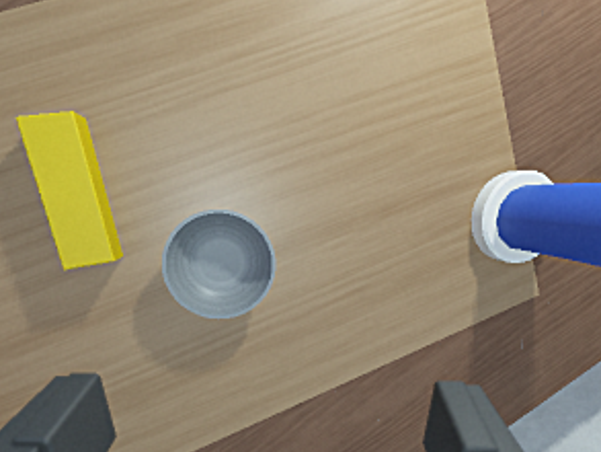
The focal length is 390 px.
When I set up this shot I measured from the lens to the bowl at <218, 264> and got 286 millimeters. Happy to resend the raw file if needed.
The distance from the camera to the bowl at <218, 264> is 286 millimeters.
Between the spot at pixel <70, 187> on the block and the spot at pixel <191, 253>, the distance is 82 millimeters.
